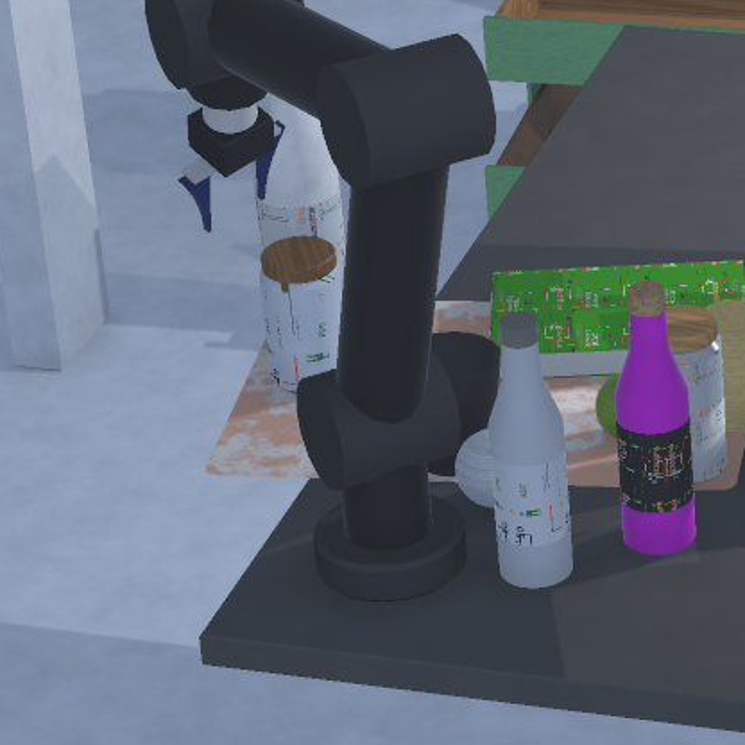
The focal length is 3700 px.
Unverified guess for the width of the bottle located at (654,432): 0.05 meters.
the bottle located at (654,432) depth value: 2.98 meters.
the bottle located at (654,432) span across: 0.06 meters.
